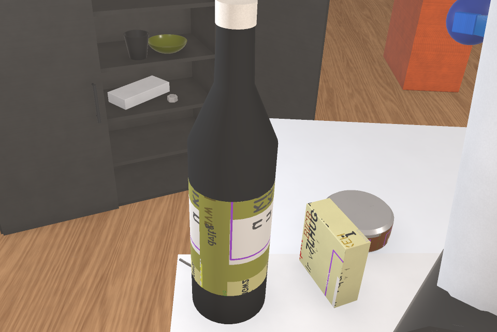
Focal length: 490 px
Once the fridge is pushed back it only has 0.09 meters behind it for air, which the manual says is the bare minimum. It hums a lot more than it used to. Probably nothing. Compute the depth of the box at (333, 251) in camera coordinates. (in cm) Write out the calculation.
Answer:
True size: about 9.4 cm
Endpoints: (305, 210), (360, 286)
Size in pixels = sqrt((360 - 305)^2 + (286 - 210)^2) = 94 px
Distance = focal length * true size / size in pixels = 490 * 9.4 / 94 = 49.0 cm
